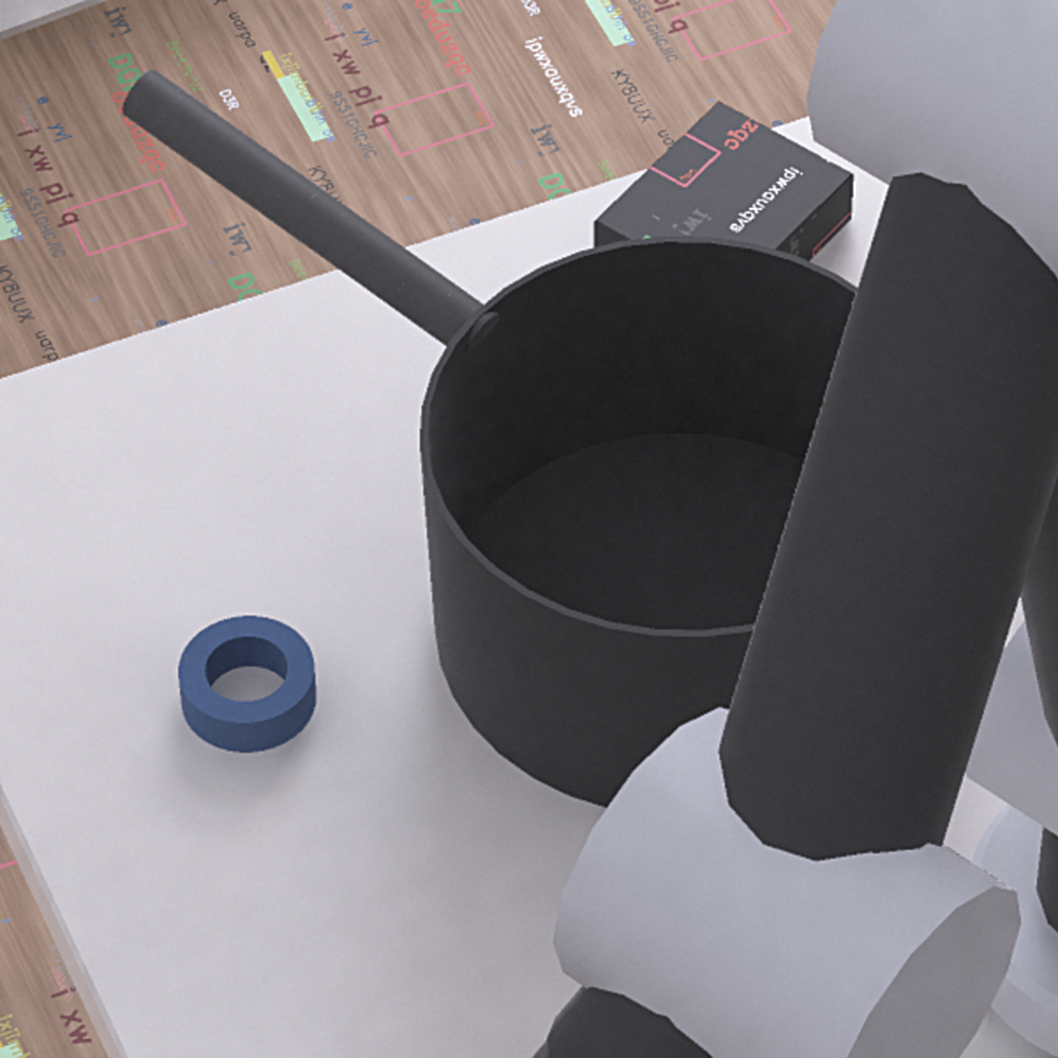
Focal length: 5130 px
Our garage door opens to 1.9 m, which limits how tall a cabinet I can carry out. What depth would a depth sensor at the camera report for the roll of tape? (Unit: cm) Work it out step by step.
True size: about 5.1 cm
Edge pixels: (181, 688), (314, 679)
Apparent size = sqrt((314 - 181)^2 + (688 - 679)^2) = 133 px
Depth = focal length * true size / apparent size = 5130 * 5.1 / 133 = 196.7 cm
